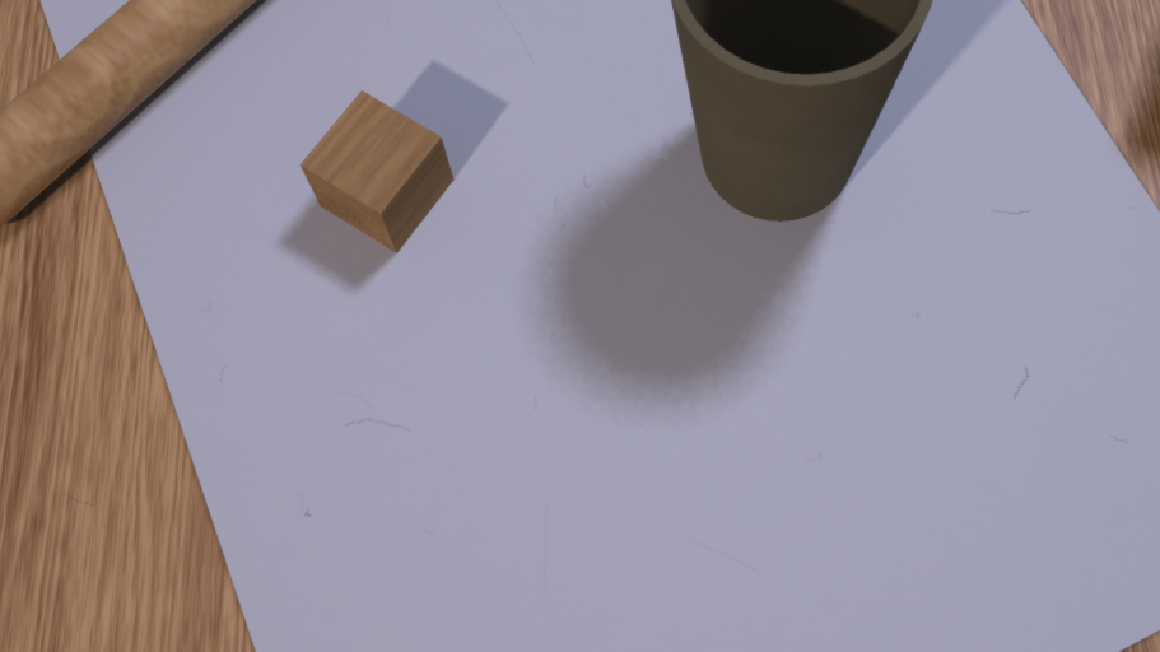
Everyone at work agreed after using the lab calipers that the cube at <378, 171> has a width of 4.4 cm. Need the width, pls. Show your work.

Actual span = 4.4 cm (your figure)
No estimate is needed, so the answer is 4.4 cm.
